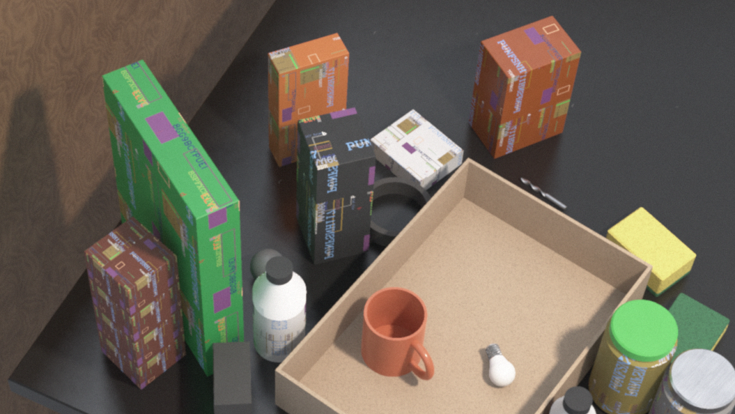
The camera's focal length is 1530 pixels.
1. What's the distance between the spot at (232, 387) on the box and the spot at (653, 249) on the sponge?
around 0.54 m
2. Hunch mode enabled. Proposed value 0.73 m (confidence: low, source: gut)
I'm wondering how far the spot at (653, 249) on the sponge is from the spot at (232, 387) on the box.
around 0.54 m
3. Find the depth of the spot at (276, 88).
around 1.83 m
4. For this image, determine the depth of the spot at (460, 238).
around 1.89 m
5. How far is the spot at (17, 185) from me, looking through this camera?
around 1.86 m
